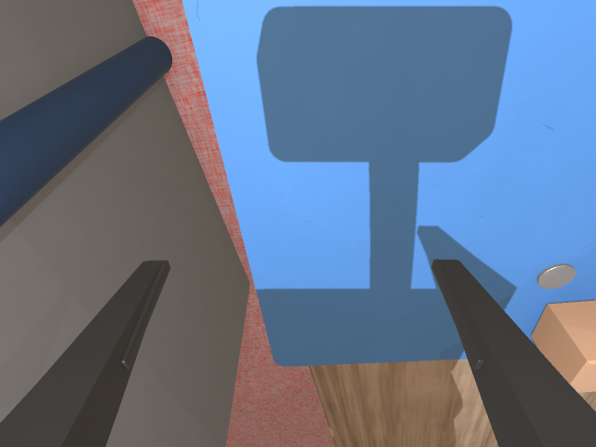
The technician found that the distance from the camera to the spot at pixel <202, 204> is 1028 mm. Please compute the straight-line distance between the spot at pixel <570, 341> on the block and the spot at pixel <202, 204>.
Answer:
954 mm
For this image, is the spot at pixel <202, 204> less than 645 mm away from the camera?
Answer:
no
